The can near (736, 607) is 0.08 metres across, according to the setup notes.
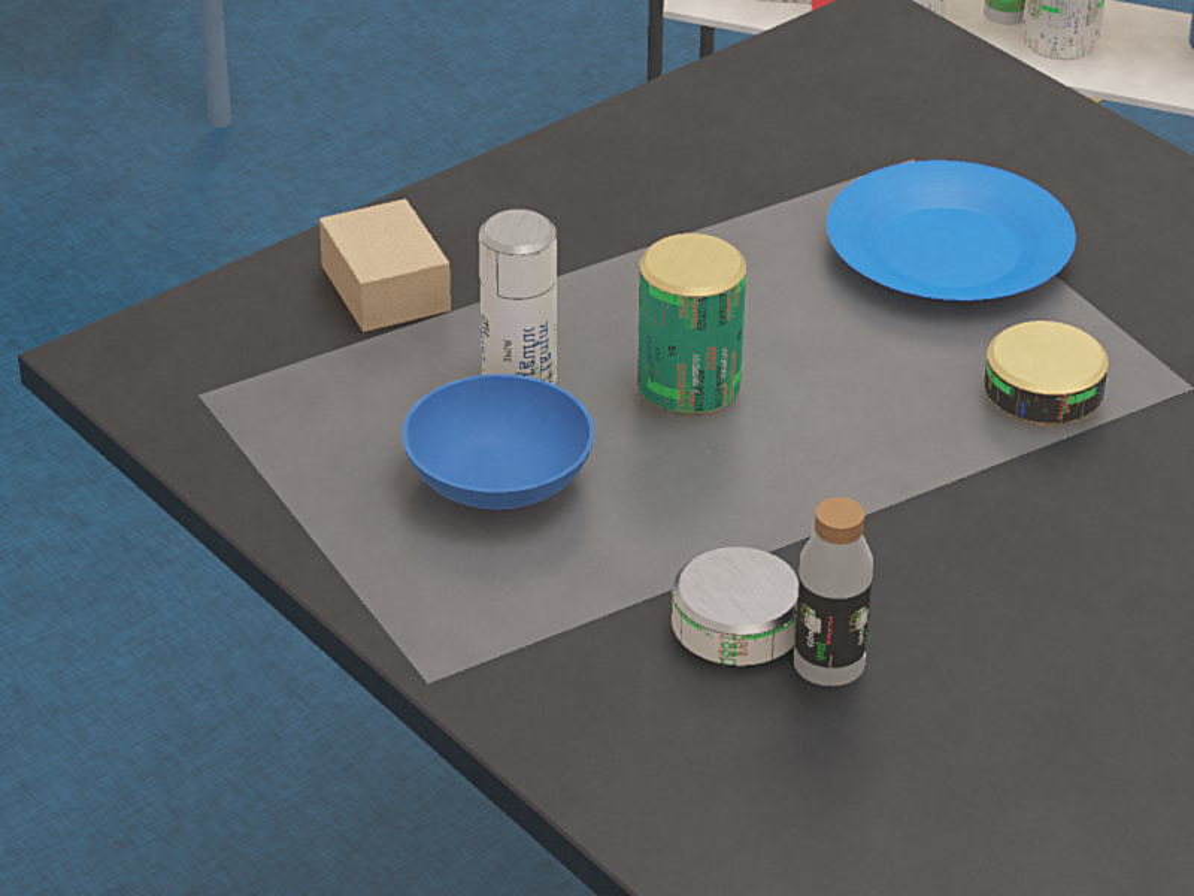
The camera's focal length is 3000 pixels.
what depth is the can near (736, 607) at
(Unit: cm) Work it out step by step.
Physical size ≈ 8.0 cm (your figure)
Edges: (672, 602), (795, 610)
Size in the image = √((795 − 672)² + (610 − 602)²) = 123 px
Depth = focal length × physical size / size in the image = 3000 × 8.0 / 123 = 195.1 cm
